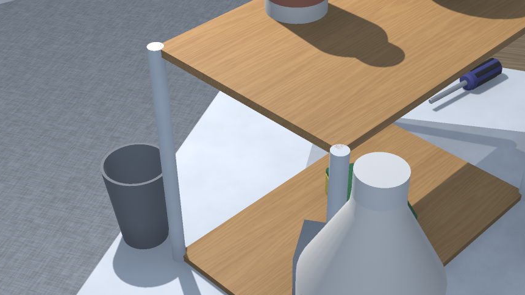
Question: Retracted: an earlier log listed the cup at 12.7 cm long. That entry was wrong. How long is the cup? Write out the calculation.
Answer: Depth ≈ 81.0 cm
Opposite edges: (127, 144), (140, 248)
Size in the image = √((140 − 127)² + (248 − 144)²) = 105 px
Focal length ≈ 810 px
Actual size = depth × size in the image ÷ focal length = 81.0 × 105 ÷ 810 = 10.5 cm
